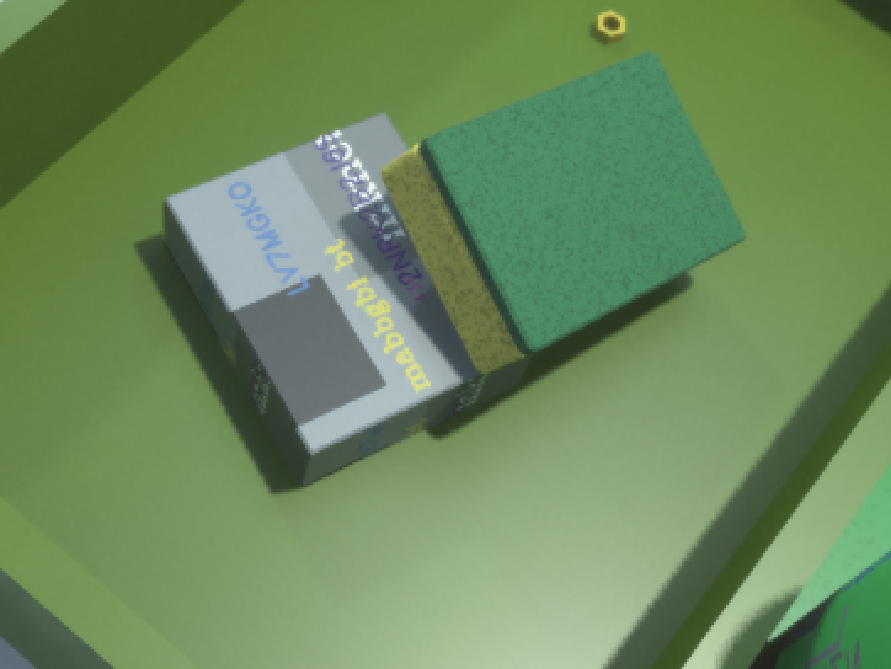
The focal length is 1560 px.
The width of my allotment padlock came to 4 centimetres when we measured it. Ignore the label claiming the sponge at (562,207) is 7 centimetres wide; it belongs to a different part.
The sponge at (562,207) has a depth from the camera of 44 centimetres.
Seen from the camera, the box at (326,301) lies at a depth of 45 centimetres.
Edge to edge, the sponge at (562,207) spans 6 centimetres.
